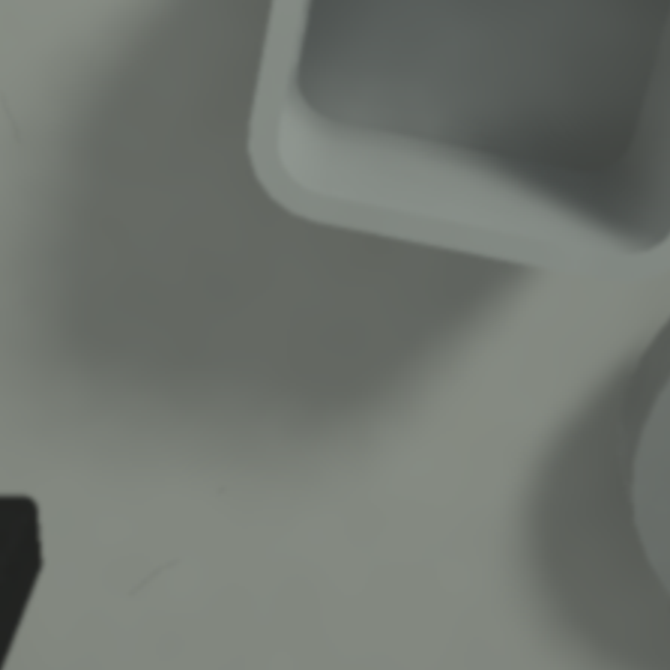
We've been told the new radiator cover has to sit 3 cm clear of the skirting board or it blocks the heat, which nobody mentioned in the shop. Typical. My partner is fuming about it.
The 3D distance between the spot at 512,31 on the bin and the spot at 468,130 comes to 2.7 cm.
